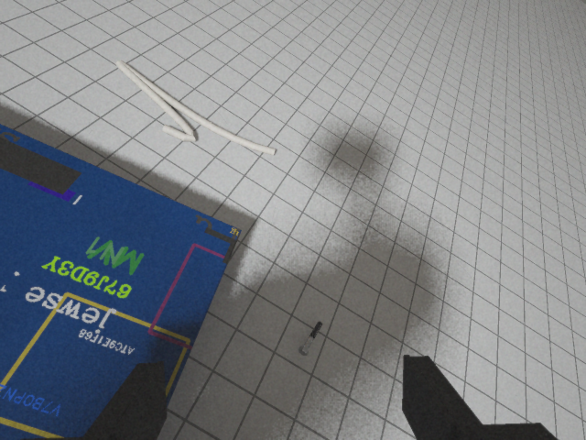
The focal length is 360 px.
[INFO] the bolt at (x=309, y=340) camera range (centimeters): 19
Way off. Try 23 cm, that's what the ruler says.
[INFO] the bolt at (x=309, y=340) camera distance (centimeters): 23
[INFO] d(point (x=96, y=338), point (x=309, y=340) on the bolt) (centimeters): 12
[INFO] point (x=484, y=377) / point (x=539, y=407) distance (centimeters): 5
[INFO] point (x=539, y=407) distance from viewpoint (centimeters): 28
